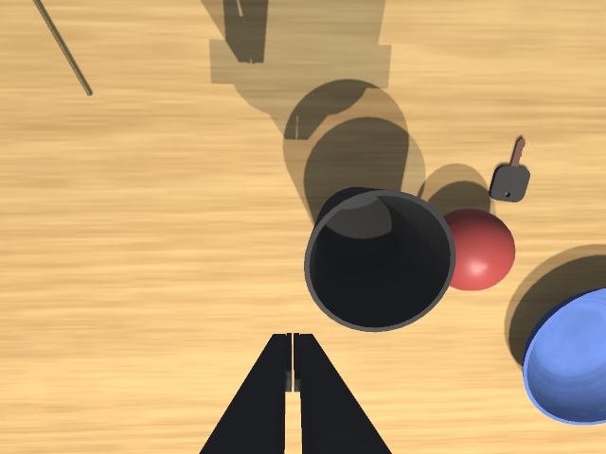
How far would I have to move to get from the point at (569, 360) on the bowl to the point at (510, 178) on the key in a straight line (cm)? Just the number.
17.3
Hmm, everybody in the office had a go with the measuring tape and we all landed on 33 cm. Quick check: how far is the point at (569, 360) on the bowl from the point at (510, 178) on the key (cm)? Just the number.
33
